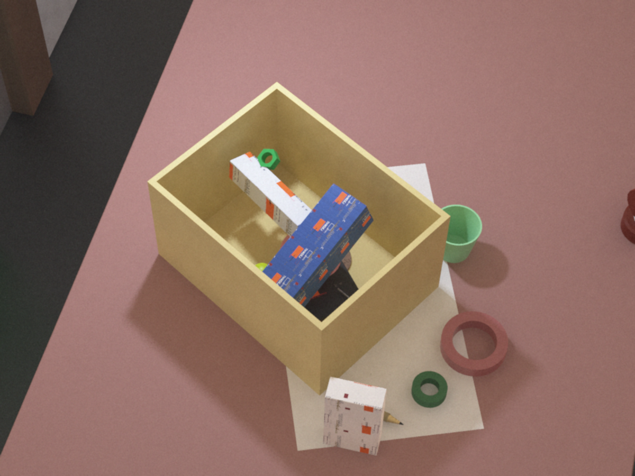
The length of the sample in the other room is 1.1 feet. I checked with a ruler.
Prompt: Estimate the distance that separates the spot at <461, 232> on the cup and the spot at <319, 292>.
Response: Close to 1 foot.

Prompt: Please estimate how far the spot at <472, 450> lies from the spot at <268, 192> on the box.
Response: Roughly 1.8 feet.

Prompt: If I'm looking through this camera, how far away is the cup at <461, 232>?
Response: That's 8 feet.

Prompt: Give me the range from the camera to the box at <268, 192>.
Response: It's about 7.5 feet away.

